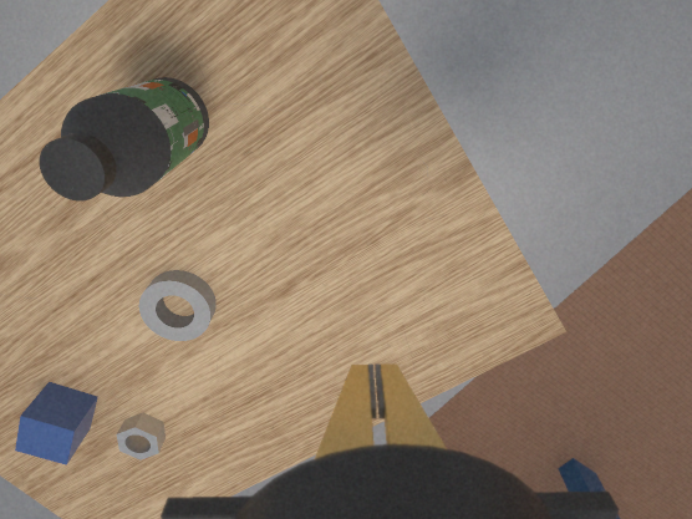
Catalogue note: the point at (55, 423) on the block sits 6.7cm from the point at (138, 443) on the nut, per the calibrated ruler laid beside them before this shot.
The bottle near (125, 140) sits 20cm from the camera.
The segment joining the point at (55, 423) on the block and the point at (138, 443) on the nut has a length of 6.7cm.
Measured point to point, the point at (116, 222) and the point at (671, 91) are 33.7cm apart.
